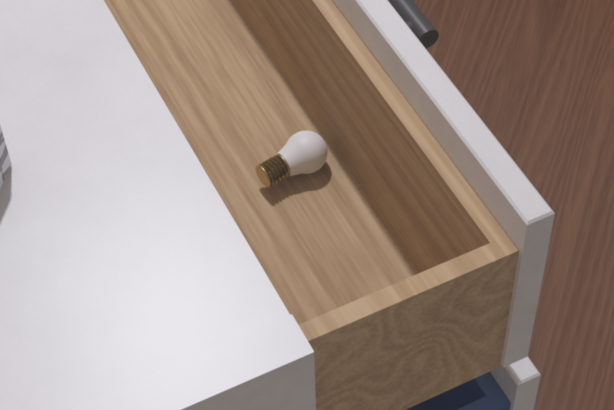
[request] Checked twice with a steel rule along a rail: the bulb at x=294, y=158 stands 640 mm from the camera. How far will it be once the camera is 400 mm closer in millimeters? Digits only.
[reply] 240
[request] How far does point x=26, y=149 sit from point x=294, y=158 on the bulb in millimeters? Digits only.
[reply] 161
